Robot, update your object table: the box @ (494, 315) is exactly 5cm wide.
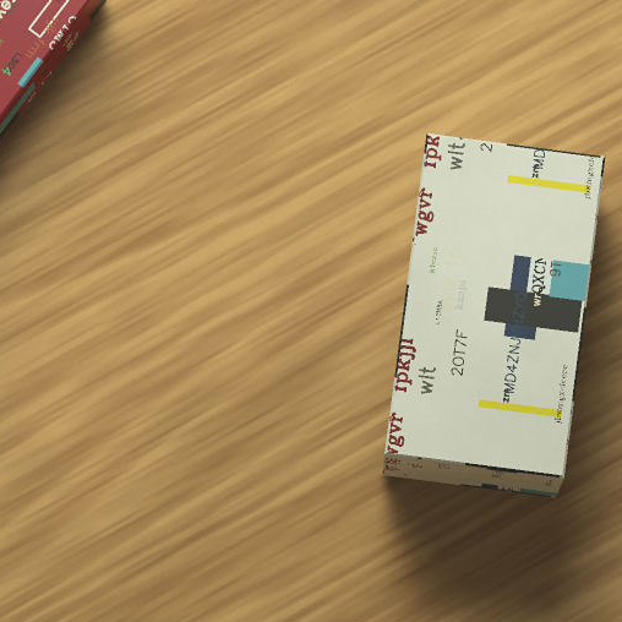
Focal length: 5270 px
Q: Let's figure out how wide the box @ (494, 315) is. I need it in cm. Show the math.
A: Physical span = 5.0 cm, as given
There's nothing to calculate: the width is 5.0 cm.
